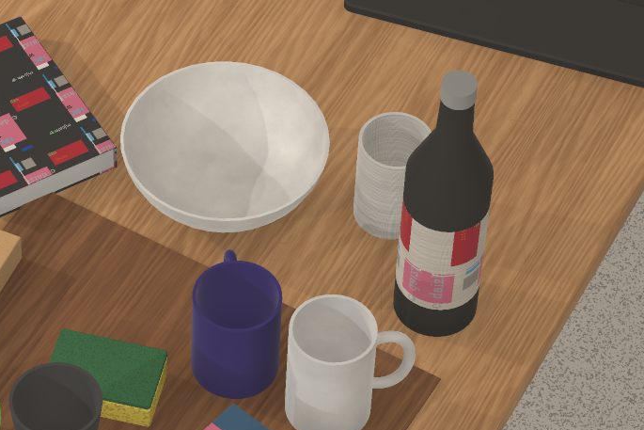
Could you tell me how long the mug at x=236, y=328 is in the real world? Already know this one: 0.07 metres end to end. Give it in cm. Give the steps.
Actual size ≈ 7.0 cm, as given
There's nothing to calculate: the length is 7.0 cm.
